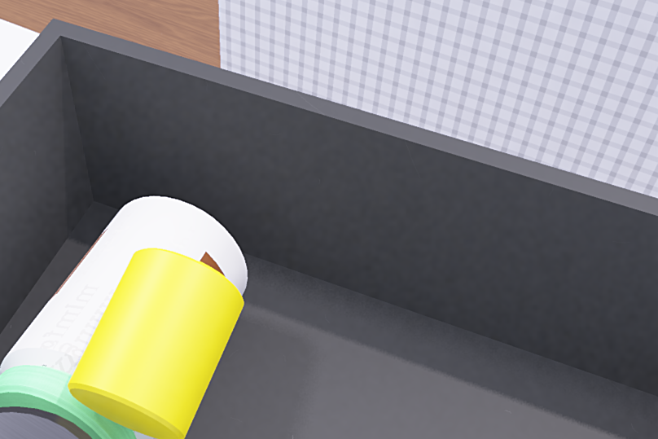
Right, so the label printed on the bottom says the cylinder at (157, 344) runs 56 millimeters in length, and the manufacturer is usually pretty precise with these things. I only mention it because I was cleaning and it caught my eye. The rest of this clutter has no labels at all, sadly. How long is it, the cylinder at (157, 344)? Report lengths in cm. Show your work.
Real size ≈ 5.6 cm (as stated)
So the length is 5.6 cm.
